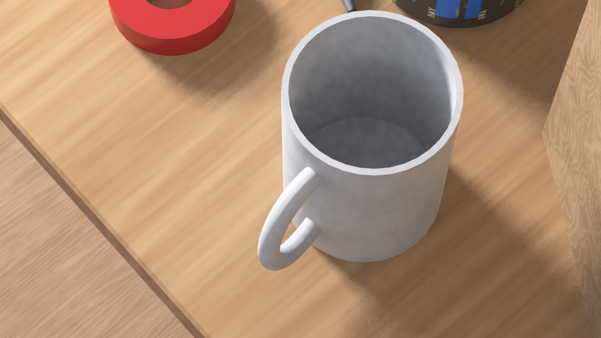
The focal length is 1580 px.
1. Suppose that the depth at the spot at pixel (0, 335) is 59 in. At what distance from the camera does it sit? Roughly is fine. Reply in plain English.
In camera coordinates, the spot at pixel (0, 335) has a depth of 59 in.
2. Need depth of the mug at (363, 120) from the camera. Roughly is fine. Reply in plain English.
The camera is separated from the mug at (363, 120) by 31 in.
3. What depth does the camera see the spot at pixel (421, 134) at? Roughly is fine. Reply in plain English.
The depth at the spot at pixel (421, 134) is 31 in.
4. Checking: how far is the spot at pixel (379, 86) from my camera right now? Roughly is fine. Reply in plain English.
The range from the camera to the spot at pixel (379, 86) is 30 in.
